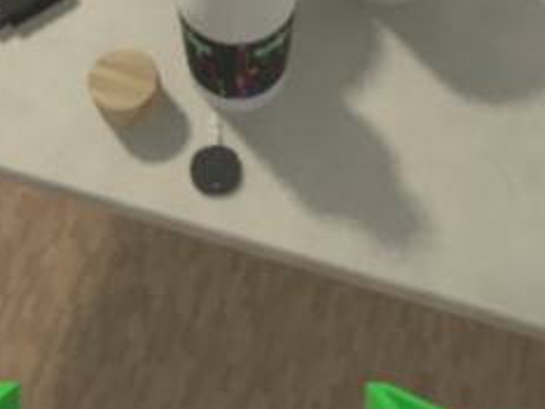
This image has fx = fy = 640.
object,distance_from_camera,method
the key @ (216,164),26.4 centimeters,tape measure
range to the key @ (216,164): 26.4 centimeters
